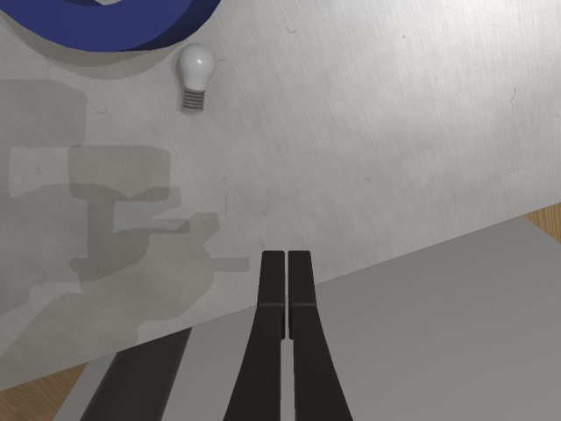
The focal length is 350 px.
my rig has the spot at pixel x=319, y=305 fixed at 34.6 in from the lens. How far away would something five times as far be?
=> 173 in
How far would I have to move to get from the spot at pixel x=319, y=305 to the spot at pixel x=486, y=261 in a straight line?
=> About 15.6 in
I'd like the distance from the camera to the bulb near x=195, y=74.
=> About 9.8 in
